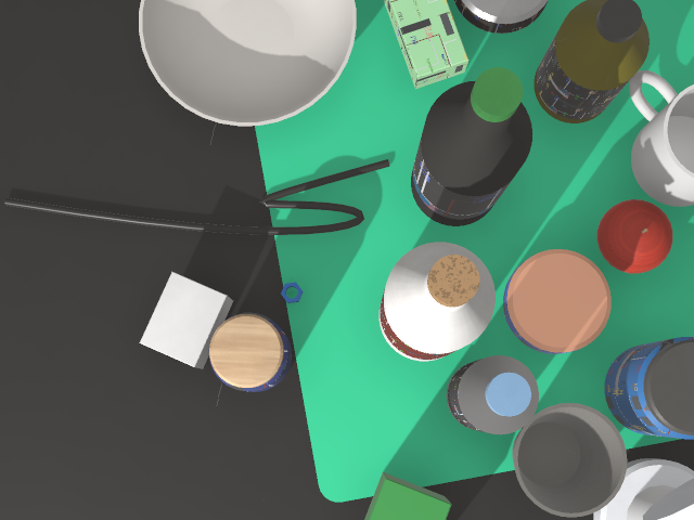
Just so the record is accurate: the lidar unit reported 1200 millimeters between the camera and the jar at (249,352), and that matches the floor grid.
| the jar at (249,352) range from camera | 1200 millimeters |
